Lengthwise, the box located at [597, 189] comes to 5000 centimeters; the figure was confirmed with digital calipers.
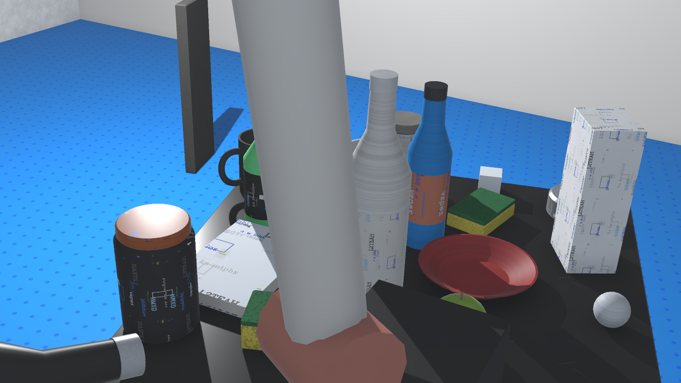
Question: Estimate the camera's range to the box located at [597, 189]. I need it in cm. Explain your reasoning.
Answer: 5000 centimeters can't be right, so I'll go by the picture.
Actual span ≈ 22.1 cm
Edge pixels: (583, 273), (612, 108)
Span in the image = sqrt((612 - 583)^2 + (273 - 108)^2) = 168 px
Focal length ≈ 790 px
Depth = focal length * actual span / span in the image = 790 * 22.1 / 168 = 103.9 cm
